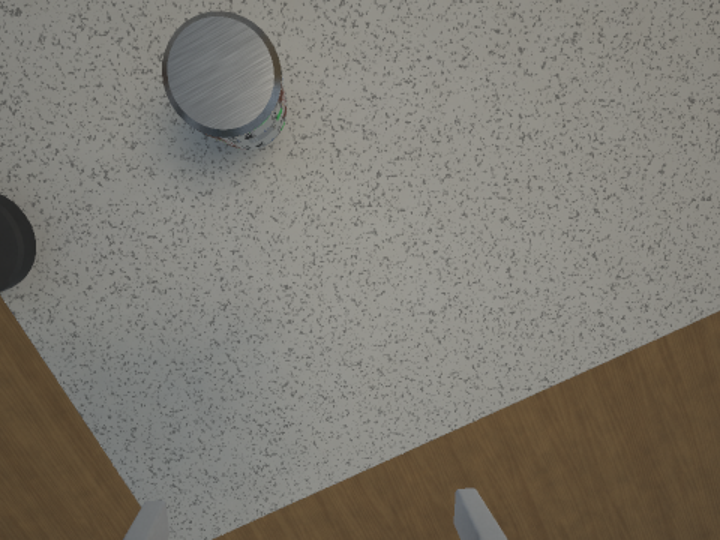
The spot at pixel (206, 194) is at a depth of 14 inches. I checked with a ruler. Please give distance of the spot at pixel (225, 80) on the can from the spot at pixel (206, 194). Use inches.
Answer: Straight line: 5.6 inches.
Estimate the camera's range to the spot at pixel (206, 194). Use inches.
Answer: It's 14 inches away.
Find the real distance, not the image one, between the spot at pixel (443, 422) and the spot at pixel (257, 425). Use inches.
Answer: It comes to 7 inches.
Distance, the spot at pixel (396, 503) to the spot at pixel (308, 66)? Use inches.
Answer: I get 52.4 inches.
